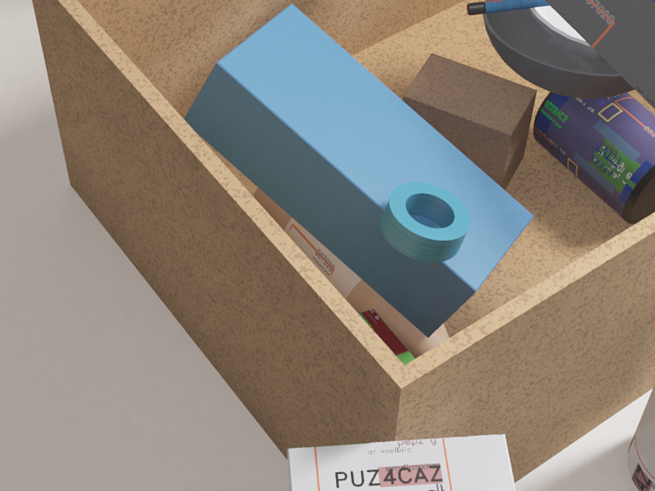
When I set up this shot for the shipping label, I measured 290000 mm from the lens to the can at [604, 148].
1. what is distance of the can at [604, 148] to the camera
Roughly 954 mm. The 290000 mm figure must have the wrong number or unit.
